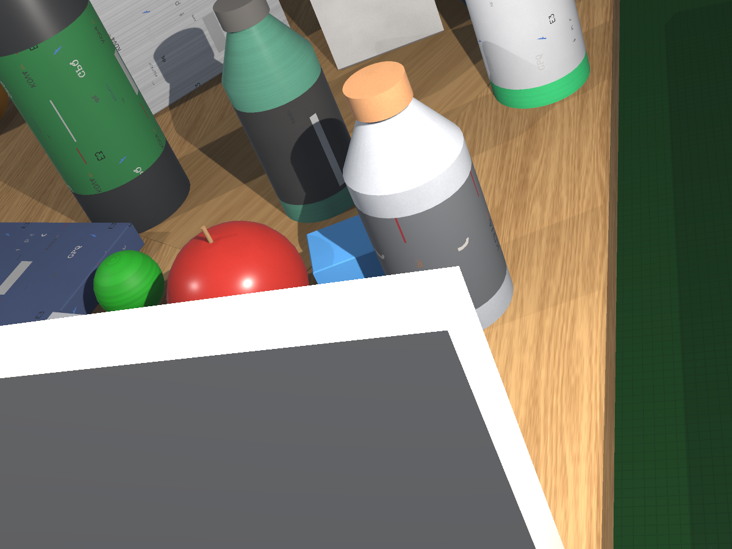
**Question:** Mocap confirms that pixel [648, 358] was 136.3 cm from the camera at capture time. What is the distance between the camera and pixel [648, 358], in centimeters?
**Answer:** 136.3

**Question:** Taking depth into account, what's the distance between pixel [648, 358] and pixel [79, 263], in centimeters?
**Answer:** 98.3

